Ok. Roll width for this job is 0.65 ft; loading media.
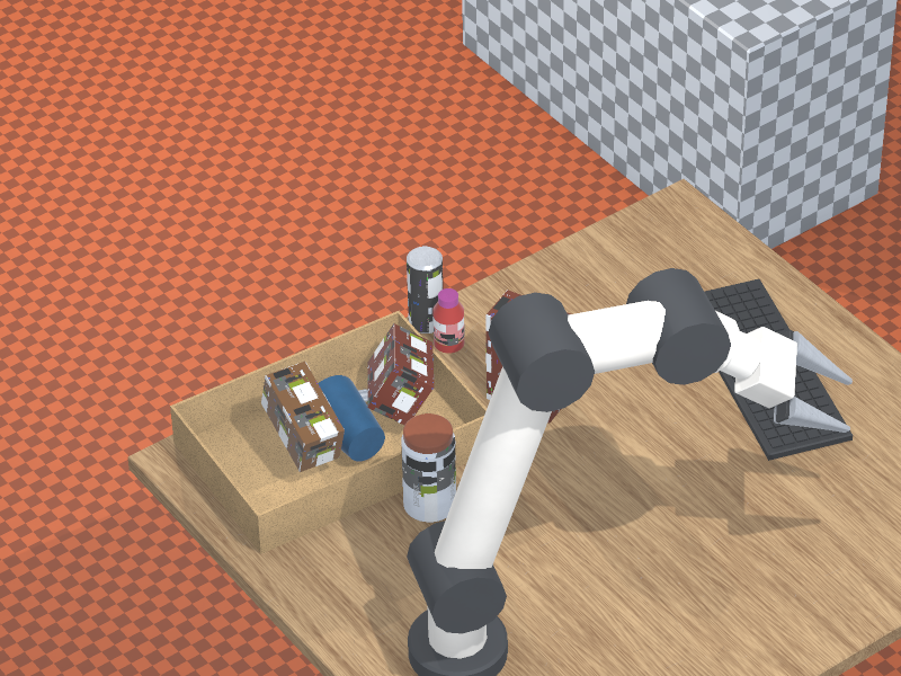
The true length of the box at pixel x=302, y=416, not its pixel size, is 0.5 ft.
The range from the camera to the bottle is 15.6 ft.
